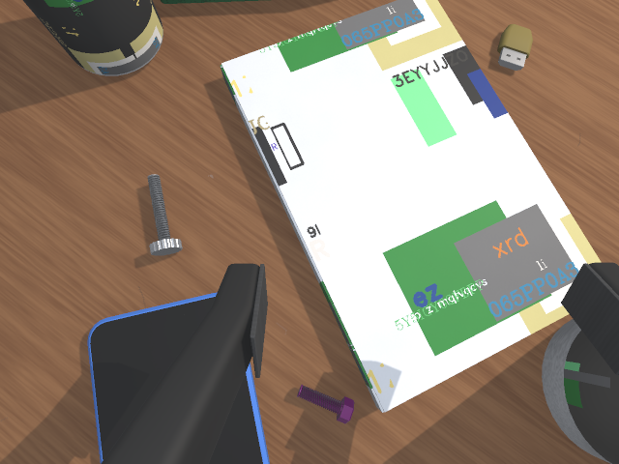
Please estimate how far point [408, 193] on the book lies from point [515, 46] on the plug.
Approximately 0.116 meters.
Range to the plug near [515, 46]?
Approximately 0.215 meters.
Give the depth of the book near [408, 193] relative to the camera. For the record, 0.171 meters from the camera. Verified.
0.171 meters.
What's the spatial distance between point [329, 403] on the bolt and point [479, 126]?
Approximately 0.146 meters.
